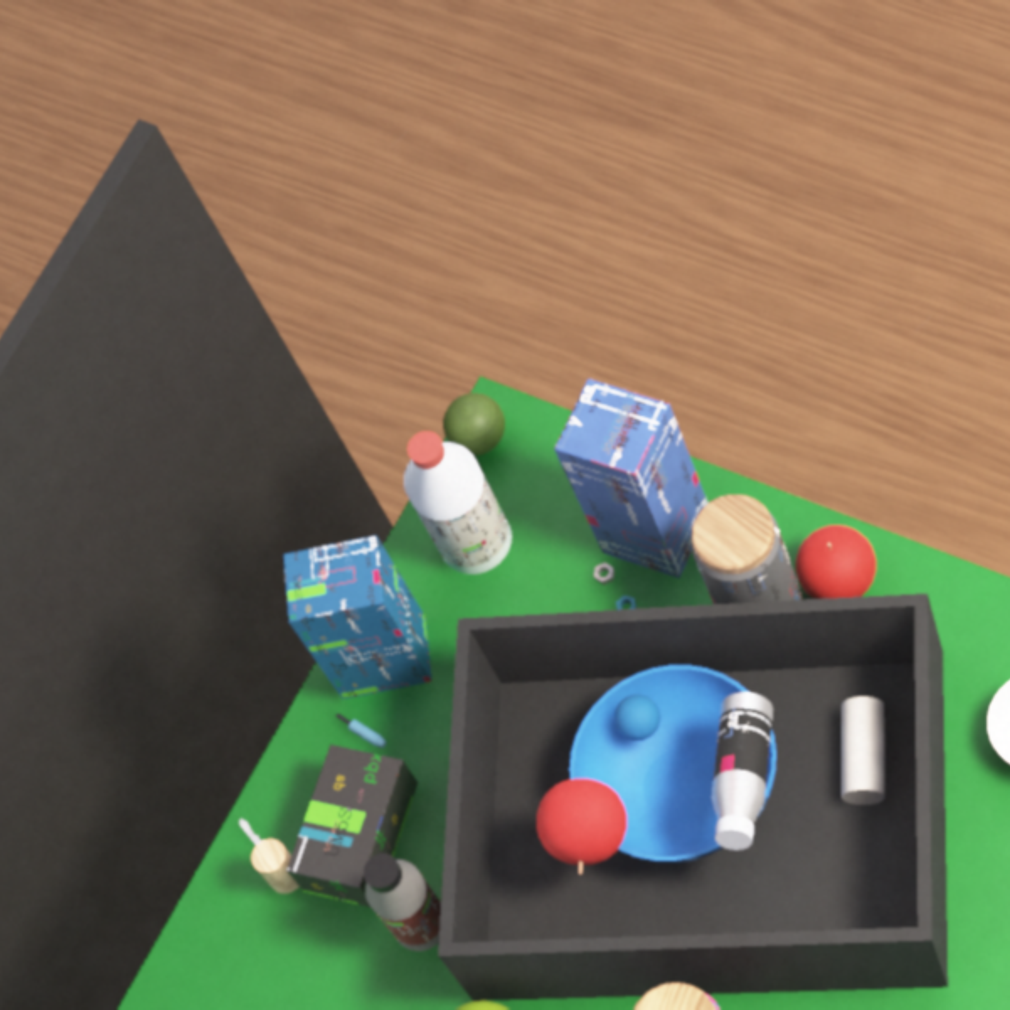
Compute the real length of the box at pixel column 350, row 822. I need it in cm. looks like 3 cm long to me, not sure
13
